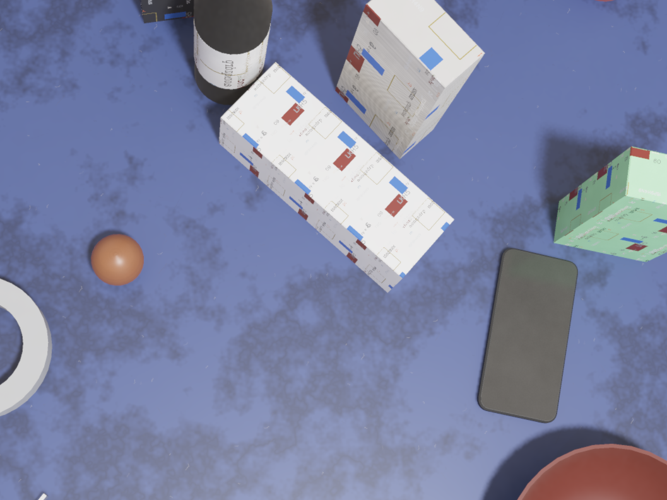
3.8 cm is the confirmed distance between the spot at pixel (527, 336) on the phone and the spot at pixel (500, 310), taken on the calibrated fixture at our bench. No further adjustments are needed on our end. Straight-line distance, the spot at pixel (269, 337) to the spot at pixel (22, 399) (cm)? 23.7
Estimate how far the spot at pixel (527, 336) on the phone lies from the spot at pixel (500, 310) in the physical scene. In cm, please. 3.8
